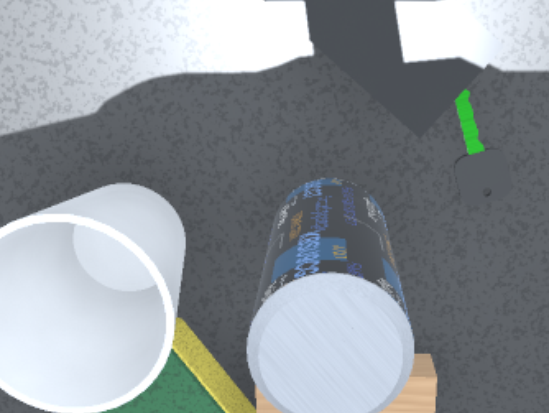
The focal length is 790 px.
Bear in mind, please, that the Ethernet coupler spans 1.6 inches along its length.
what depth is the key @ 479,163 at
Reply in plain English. Seen from the camera, the key @ 479,163 lies at a depth of 14 inches.
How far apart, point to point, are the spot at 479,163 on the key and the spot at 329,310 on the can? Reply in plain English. The straight-line distance between the spot at 479,163 on the key and the spot at 329,310 on the can is 5.8 inches.
